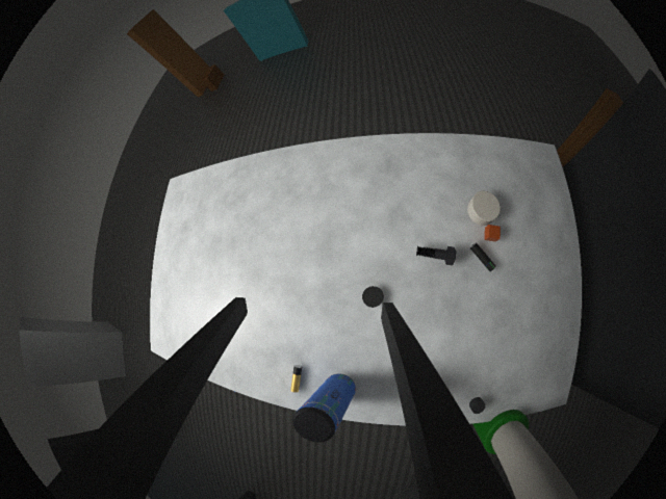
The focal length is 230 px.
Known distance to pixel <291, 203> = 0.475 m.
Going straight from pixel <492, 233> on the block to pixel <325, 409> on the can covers 0.377 m.
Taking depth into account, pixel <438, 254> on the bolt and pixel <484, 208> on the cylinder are 0.119 m apart.
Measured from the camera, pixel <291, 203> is 0.475 m away.
